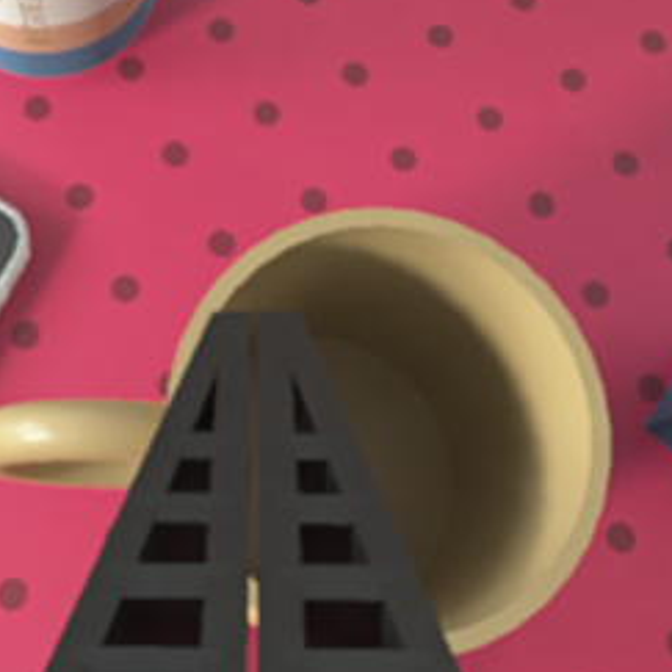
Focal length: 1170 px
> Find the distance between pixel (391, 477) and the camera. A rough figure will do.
28 centimeters.
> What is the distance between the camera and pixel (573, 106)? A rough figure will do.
31 centimeters.
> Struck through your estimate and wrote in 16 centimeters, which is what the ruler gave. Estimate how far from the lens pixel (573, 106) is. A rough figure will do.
16 centimeters.
